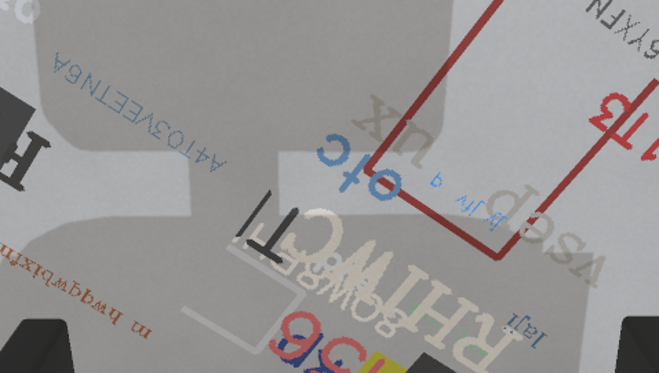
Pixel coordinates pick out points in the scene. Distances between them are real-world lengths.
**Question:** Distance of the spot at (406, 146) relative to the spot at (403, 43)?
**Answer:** Around 19 millimetres

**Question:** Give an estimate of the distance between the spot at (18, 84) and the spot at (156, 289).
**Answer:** Around 47 millimetres

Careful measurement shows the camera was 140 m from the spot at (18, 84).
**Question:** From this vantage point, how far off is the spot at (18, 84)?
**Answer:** About 139 millimetres, going by the photo. Is 140 m a typo?

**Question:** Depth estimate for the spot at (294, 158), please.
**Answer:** Around 144 millimetres

